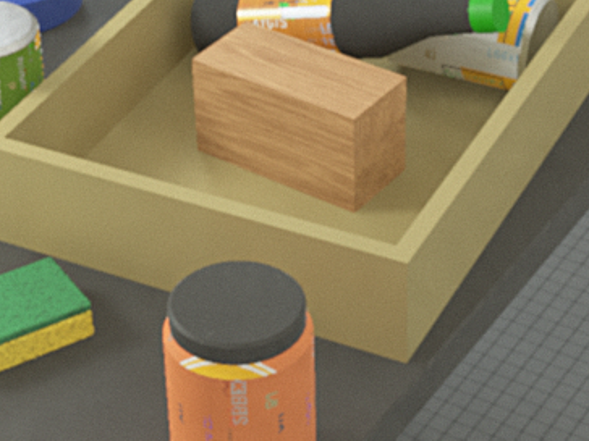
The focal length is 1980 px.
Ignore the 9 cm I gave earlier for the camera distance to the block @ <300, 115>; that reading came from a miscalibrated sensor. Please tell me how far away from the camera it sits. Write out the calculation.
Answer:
Physical span ~ 15.1 cm
Endpoints: (193, 79), (403, 153)
Span in pixels = sqrt((403 - 193)**2 + (153 - 79)**2) = 223 px
Distance from the camera = focal length * physical span / span in pixels = 1980 * 15.1 / 223 = 134.1 cm
